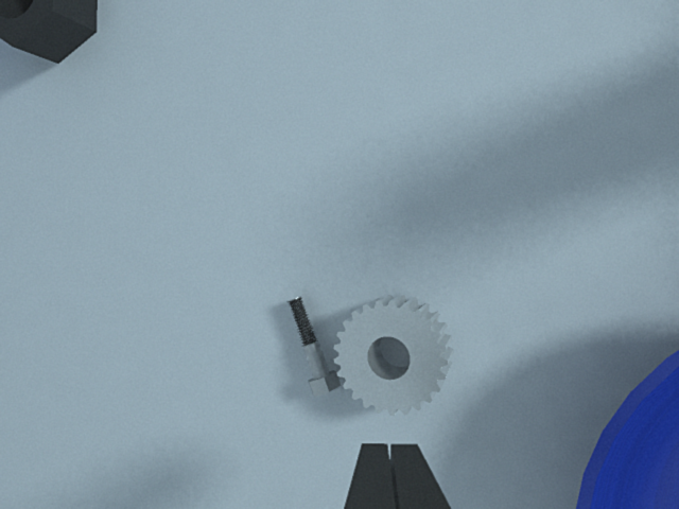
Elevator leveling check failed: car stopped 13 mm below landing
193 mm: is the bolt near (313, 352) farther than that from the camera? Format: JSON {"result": false}
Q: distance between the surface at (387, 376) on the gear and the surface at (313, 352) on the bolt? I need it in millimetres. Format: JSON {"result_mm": 27}
